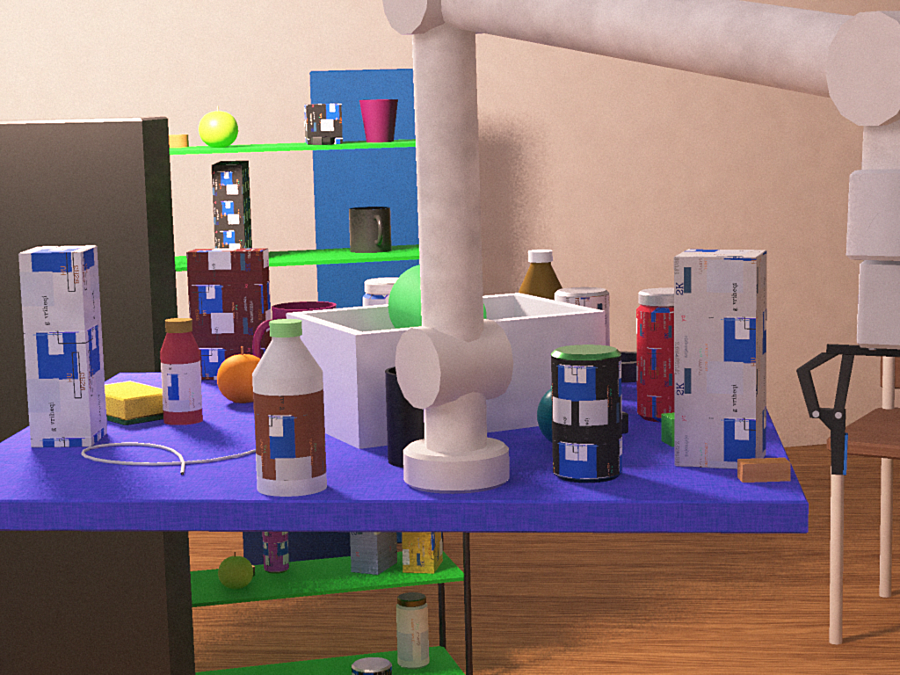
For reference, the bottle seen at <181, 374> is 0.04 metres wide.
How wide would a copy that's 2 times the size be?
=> 0.08 metres.
